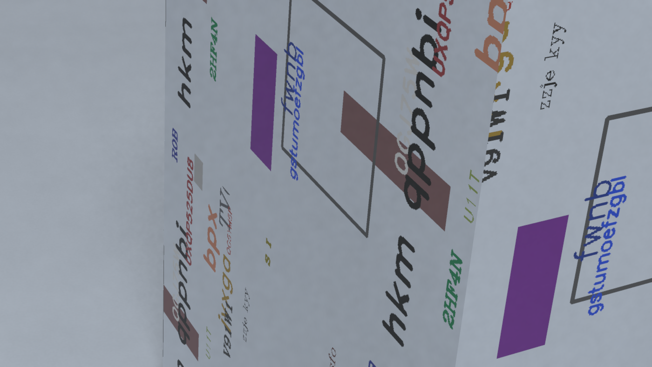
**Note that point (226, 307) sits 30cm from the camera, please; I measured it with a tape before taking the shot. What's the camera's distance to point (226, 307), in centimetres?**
30

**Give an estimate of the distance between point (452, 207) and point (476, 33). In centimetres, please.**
2.9

